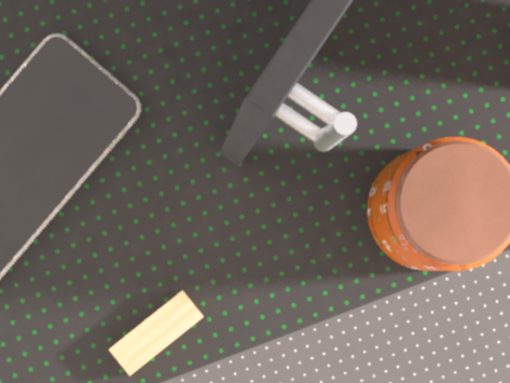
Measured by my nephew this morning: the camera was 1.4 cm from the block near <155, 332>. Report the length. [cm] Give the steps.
1.4 cm can't be right, so I'll go by the picture.
Depth ≈ 135.9 cm
Endpoints: (120, 361), (192, 303)
Size in the image = sqrt((192 - 120)^2 + (361 - 303)^2) = 92 px
Focal length ≈ 2290 px
Actual size = depth * size in the image / focal length = 135.9 * 92 / 2290 = 5.5 cm
